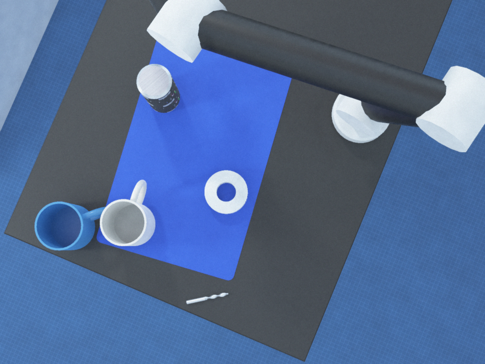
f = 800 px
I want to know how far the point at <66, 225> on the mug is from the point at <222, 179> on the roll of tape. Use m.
approx. 0.266 m
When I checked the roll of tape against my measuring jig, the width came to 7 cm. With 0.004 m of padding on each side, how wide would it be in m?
0.078 m
